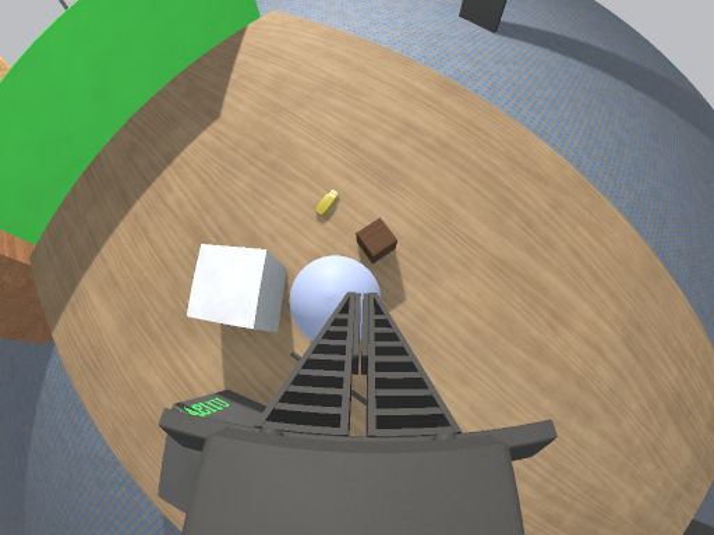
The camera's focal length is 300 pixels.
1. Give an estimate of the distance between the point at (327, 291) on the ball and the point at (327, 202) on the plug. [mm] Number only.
112
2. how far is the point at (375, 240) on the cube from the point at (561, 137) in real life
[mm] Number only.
1393
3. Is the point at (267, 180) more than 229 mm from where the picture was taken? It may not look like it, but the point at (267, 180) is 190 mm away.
No.
